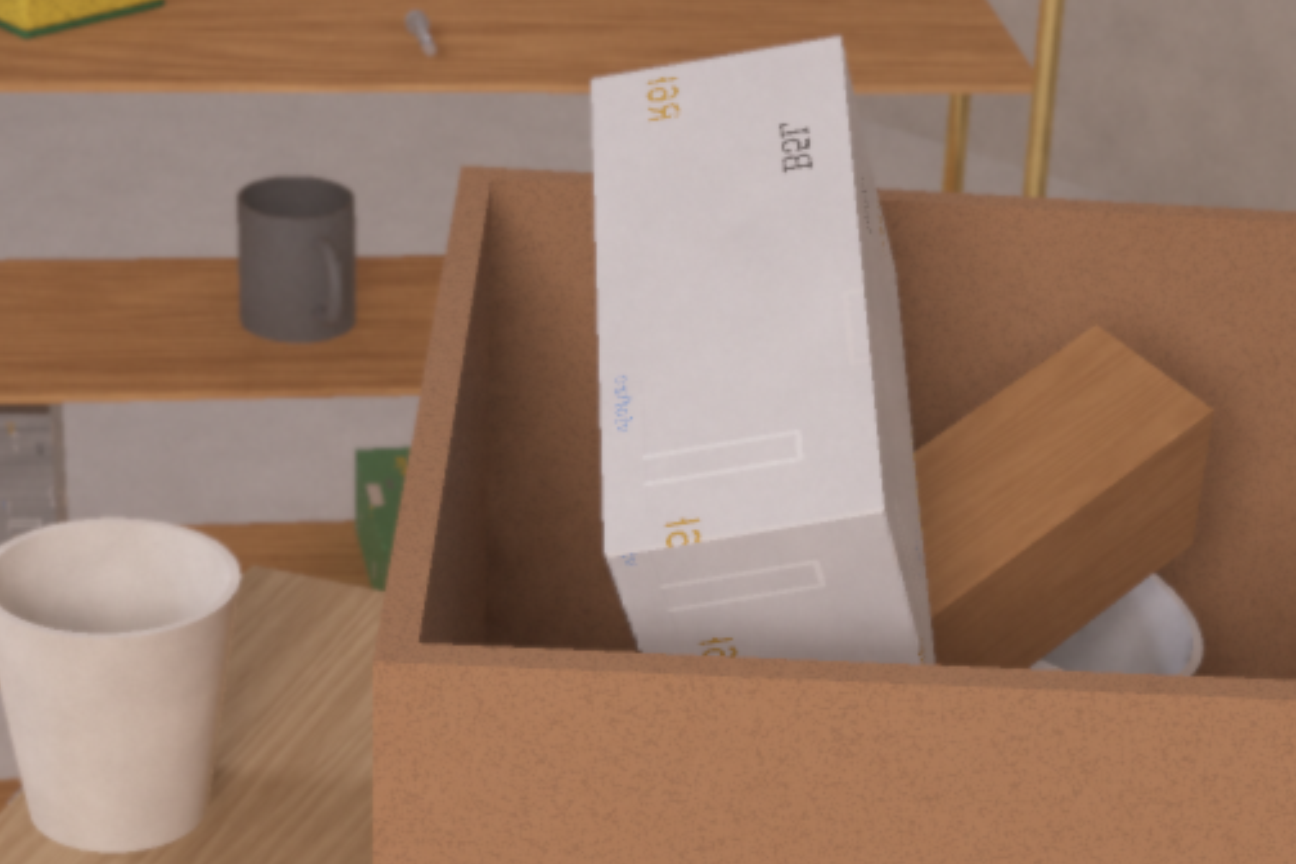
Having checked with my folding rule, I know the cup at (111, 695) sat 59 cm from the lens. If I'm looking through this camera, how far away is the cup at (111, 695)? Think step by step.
Depth = 59.0 cm (given)
No estimate is needed, so the answer is 59.0 cm.
